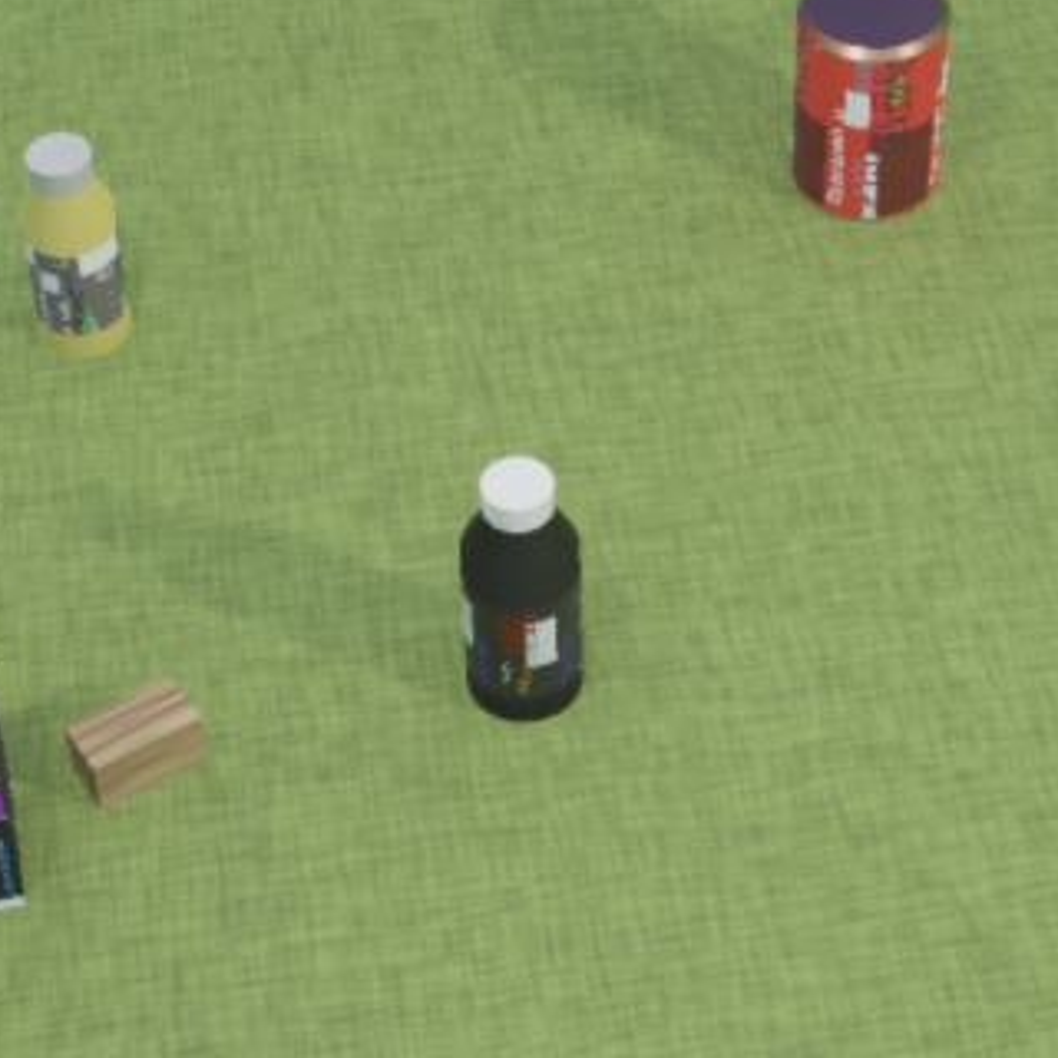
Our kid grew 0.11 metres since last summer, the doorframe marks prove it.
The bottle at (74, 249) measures 0.04 metres across.
